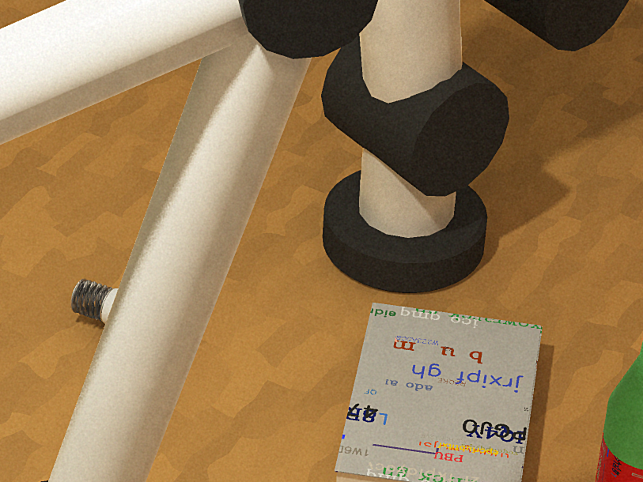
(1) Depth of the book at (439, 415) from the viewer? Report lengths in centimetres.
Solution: About 162 cm
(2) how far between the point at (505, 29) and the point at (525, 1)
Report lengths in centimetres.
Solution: About 28 cm
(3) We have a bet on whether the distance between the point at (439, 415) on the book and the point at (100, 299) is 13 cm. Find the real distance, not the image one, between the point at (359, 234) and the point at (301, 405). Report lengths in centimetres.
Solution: About 16 cm
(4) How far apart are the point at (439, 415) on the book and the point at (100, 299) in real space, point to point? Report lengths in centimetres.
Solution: About 26 cm
